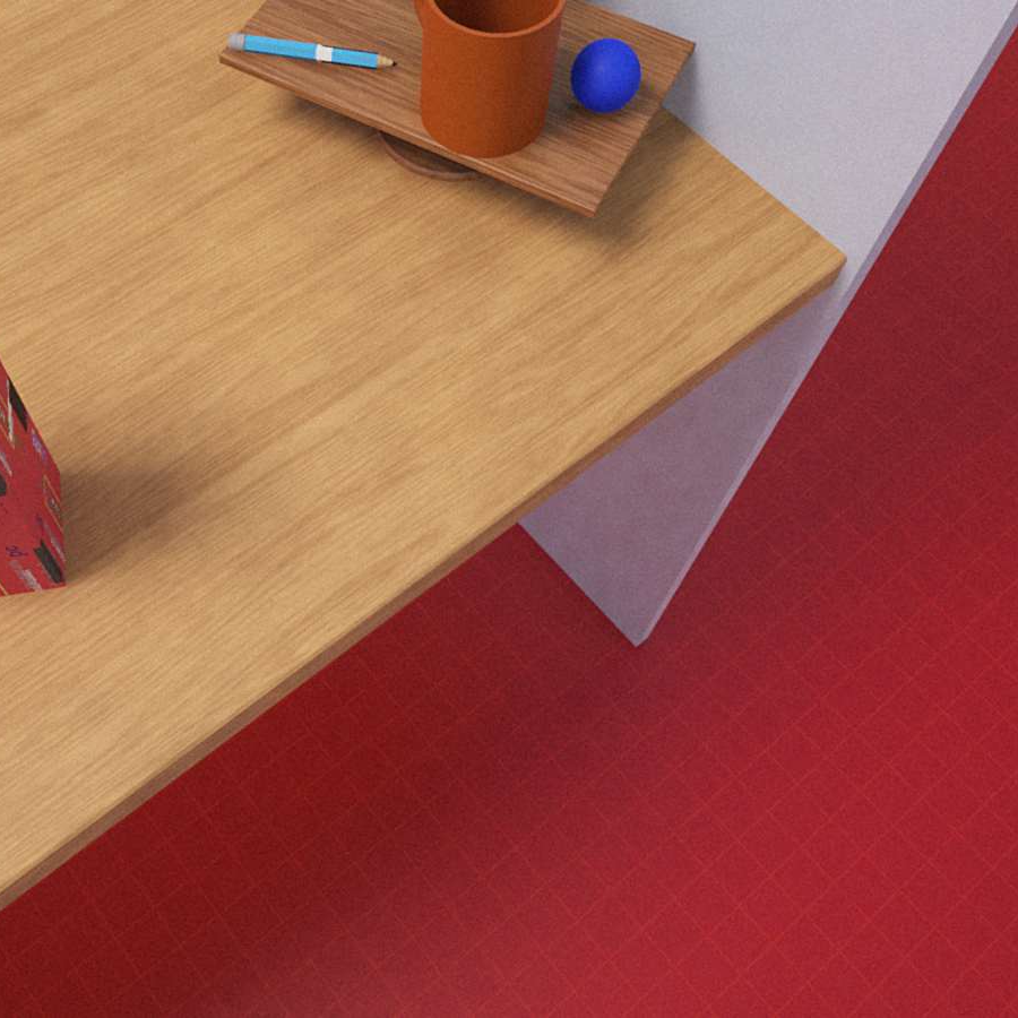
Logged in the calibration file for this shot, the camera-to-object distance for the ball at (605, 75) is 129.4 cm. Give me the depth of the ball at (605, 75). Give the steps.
Distance from the camera ~ 129.4 cm (given)
No estimate is needed, so the answer is 129.4 cm.
